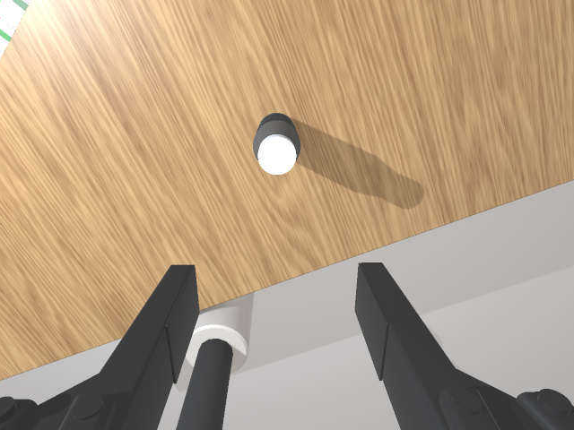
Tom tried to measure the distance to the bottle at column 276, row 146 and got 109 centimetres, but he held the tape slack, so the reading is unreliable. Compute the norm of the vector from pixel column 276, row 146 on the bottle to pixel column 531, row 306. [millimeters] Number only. 1671
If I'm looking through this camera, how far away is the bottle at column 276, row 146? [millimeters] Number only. 270
